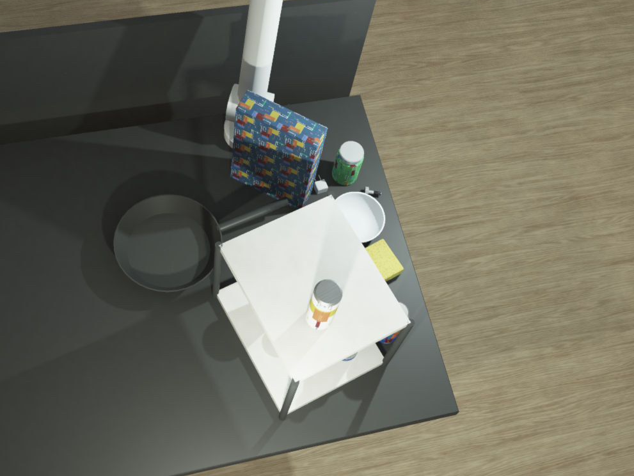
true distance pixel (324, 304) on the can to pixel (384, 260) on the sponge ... 48 cm
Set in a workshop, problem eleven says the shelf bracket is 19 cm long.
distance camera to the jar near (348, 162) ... 207 cm
